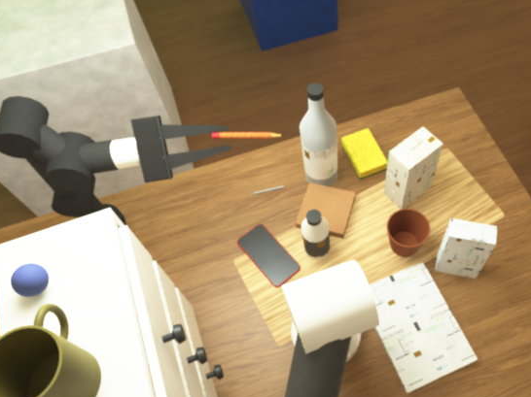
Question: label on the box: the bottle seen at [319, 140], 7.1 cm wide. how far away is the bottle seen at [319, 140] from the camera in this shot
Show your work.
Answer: Physical size ≈ 7.1 cm (your figure)
Opposite edges: (301, 135), (336, 133)
Apparent size = √((336 − 301)² + (135 − 133)²) = 35 px
Focal length ≈ 520 px
Depth = focal length × physical size ÷ apparent size = 520 × 7.1 ÷ 35 = 105.5 cm
